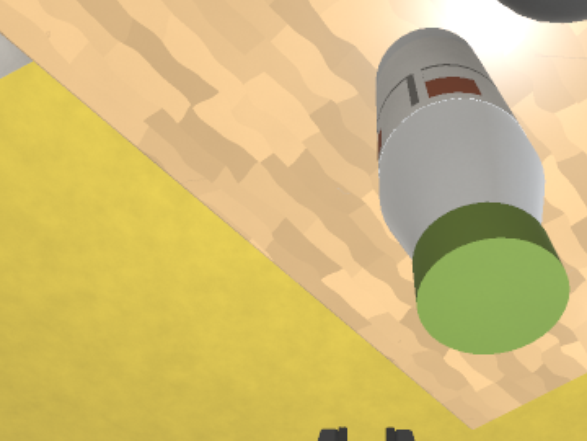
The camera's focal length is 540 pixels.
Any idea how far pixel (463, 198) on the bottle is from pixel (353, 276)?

Approx. 17 cm.

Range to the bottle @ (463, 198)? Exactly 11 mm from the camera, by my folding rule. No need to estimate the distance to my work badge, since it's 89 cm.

11 mm can't be right. It looks like about 11 cm.

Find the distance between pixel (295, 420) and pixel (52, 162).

Approx. 82 cm.

